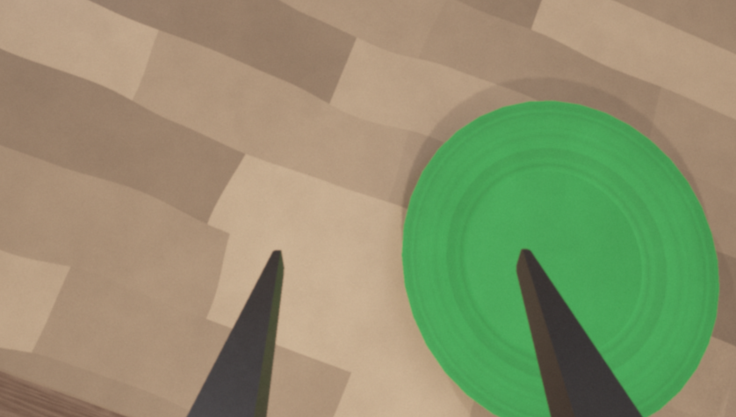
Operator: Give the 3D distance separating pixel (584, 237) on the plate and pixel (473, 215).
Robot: approx 8.7 centimetres
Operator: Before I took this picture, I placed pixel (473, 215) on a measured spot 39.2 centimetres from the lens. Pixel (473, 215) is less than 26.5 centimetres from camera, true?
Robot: nope
